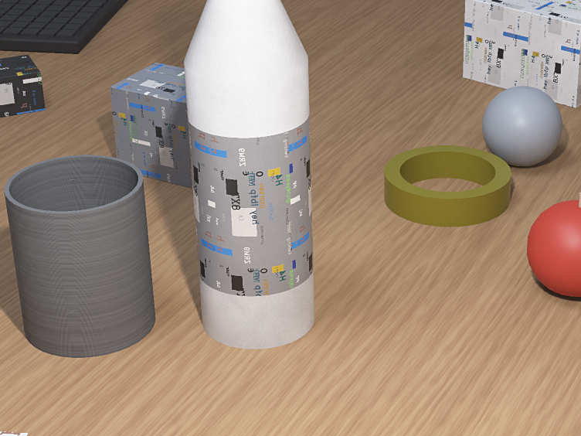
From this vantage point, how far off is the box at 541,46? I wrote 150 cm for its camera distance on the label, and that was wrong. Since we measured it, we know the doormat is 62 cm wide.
124.4 cm
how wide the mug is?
8.5 cm
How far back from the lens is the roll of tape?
102.7 cm
